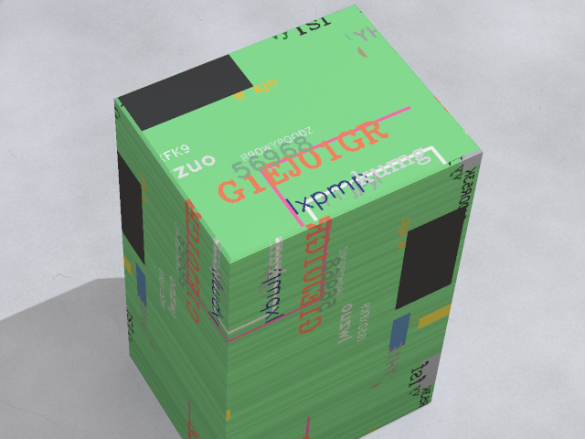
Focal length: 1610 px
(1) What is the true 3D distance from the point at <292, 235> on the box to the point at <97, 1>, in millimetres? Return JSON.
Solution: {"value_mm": 247}
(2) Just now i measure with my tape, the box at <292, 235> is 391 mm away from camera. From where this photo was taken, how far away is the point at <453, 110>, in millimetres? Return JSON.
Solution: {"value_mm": 583}
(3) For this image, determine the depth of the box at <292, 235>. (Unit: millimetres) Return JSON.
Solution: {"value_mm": 391}
